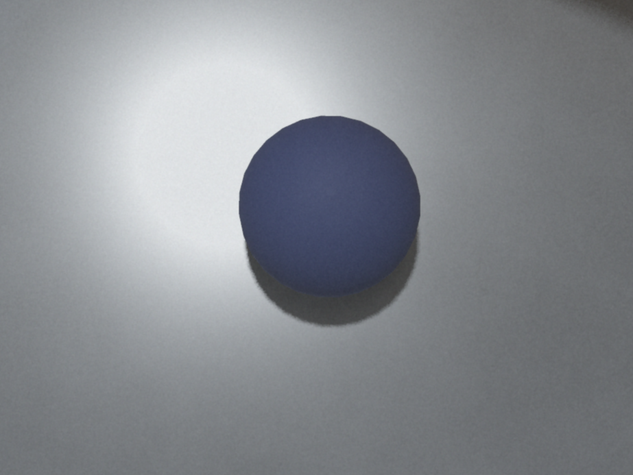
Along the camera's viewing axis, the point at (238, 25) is 15.6 inches out.
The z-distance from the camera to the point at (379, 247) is 14 inches.
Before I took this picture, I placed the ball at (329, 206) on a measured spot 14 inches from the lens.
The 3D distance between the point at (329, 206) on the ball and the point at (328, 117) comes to 1 inch.
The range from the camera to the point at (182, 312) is 15.4 inches.
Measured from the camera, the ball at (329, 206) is 14 inches away.
